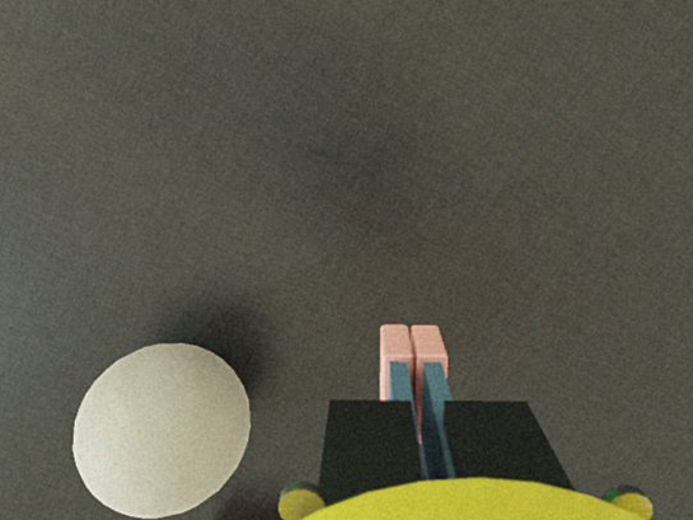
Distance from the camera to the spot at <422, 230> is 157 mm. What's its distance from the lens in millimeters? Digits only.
157
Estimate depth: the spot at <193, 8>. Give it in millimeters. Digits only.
139
